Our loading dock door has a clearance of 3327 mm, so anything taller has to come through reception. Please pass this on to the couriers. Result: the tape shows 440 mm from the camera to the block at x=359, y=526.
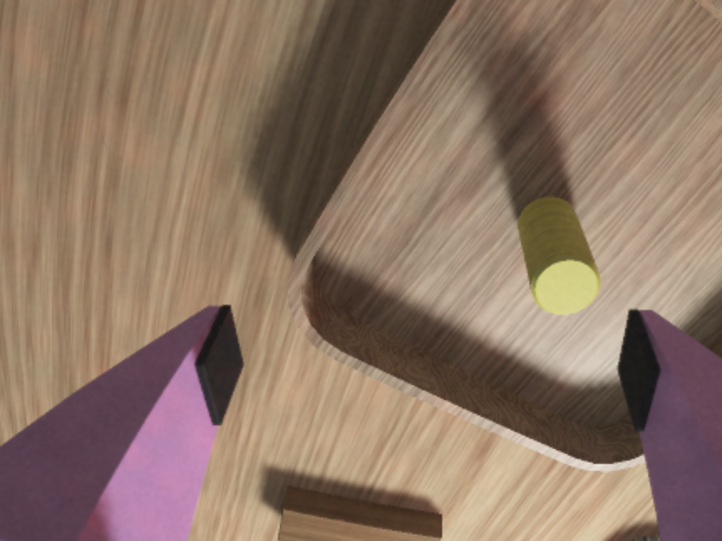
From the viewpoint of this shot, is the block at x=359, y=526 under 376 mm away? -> Nope.
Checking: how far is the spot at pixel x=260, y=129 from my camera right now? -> About 317 mm.
